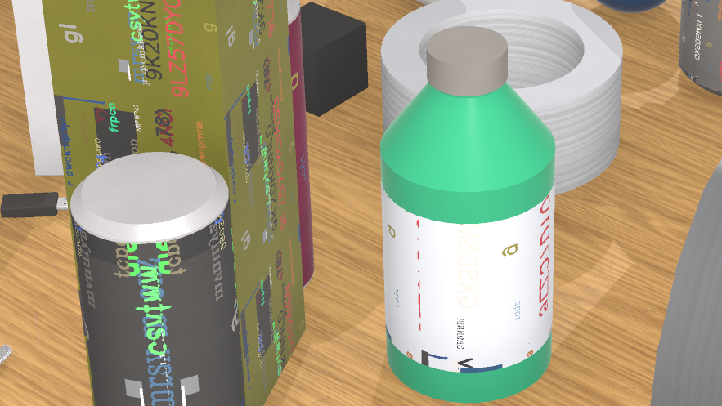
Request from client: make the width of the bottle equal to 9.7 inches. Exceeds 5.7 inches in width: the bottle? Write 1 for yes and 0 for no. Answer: 0
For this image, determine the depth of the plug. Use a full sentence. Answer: Measured from the camera, the plug is 36.4 inches away.
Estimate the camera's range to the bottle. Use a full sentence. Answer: Seen from the camera, the bottle lies at a depth of 30.2 inches.
